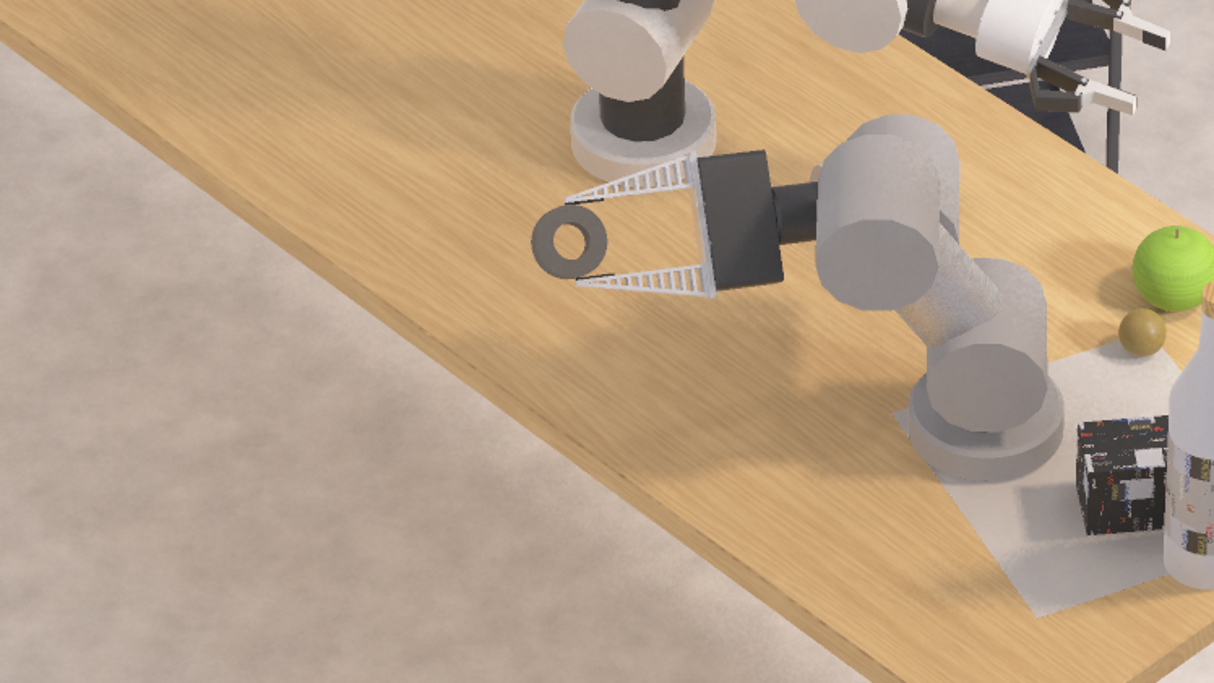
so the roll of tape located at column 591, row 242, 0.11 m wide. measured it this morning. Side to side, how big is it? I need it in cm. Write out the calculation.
Real span = 11.0 cm, as given
Answer: 11.0 cm
